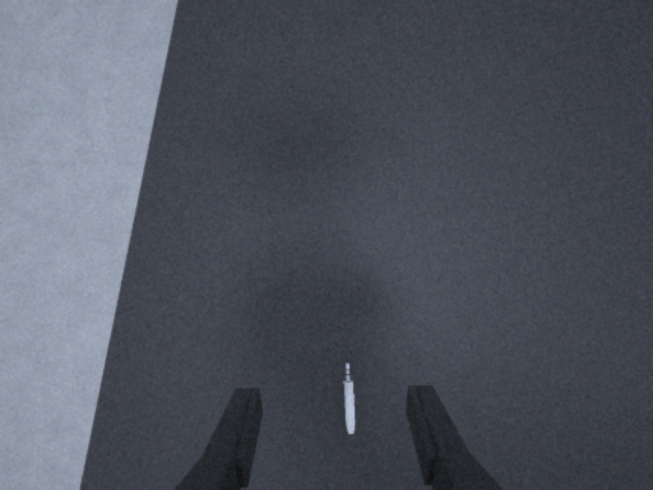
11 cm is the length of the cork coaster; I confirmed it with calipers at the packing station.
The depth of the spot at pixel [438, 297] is 26 cm.
